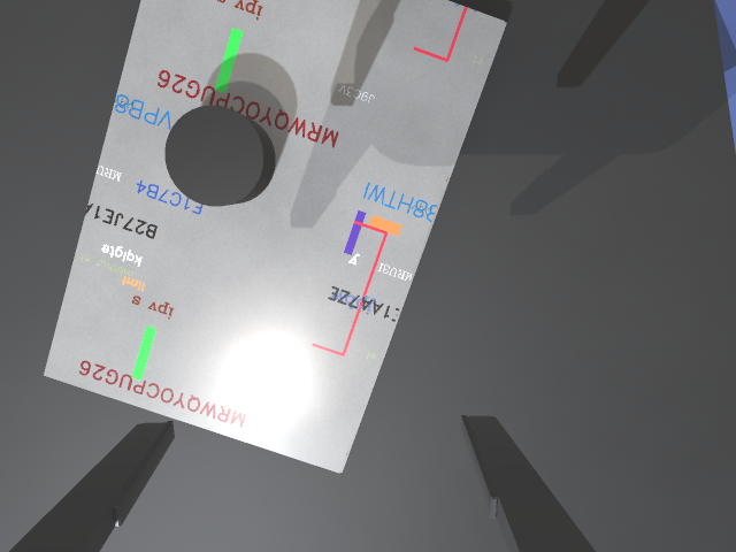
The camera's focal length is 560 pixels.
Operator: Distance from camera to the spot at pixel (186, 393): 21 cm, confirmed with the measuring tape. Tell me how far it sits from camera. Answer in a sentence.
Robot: That's 21 cm.
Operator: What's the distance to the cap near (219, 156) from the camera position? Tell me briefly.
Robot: 17.5 cm from the camera.
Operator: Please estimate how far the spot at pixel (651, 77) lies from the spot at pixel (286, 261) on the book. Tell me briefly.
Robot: 14.4 cm
